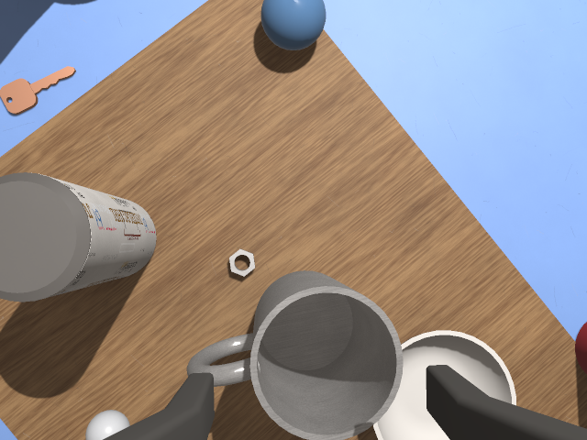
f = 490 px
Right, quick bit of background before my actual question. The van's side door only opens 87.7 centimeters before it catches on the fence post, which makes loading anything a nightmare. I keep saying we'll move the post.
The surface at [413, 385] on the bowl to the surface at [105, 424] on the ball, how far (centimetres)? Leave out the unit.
20

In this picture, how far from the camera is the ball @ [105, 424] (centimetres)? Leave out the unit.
30.2

